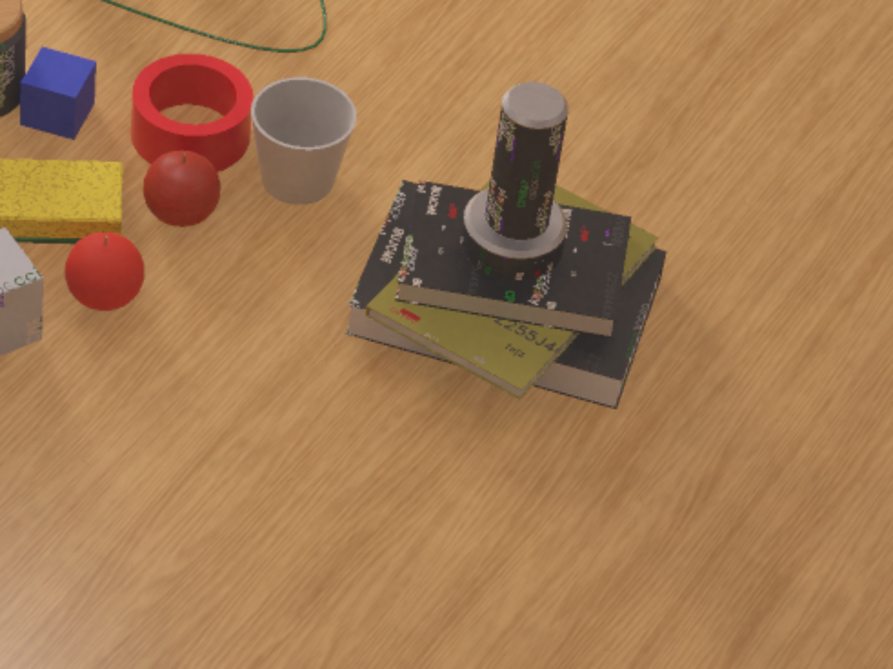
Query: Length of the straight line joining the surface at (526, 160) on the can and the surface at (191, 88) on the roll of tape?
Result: It's about 41 centimeters.
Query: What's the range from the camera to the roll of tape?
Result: Looks like 298 centimeters.
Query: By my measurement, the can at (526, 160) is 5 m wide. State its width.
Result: About 5 centimeters, going by the photo. Is 5 m a typo?
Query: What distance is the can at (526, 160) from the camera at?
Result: About 269 centimeters from the camera.
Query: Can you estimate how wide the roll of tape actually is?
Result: I'd put it at 10 centimeters.
